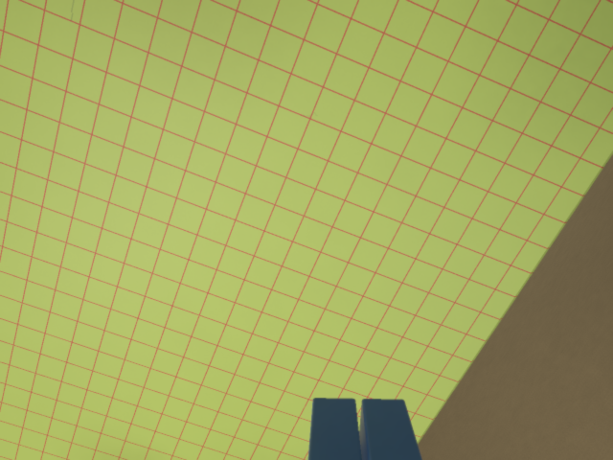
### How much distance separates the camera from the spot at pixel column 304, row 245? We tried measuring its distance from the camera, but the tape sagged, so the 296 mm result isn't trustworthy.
Roughly 222 mm from the viewpoint.

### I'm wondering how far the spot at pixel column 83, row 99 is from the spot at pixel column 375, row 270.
Around 132 mm.

